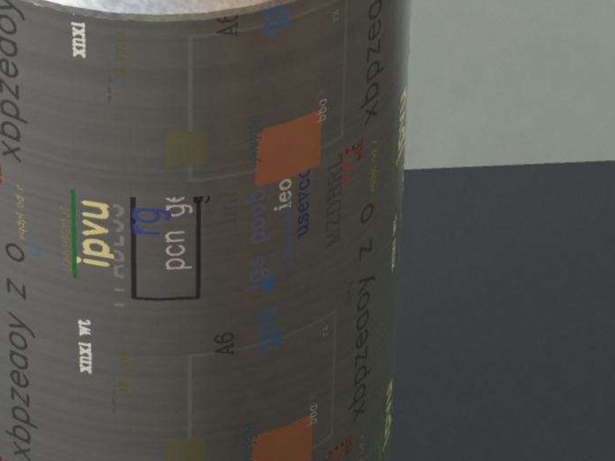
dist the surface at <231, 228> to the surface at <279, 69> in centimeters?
Around 2.4 centimeters, point to point.
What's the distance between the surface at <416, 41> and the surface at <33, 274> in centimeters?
That's roughly 41.5 centimeters.
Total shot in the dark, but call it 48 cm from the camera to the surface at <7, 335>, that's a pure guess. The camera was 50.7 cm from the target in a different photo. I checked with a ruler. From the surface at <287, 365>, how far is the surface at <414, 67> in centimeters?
40.6 centimeters or so.
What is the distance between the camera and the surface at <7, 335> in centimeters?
Estimated at 47.2 centimeters.
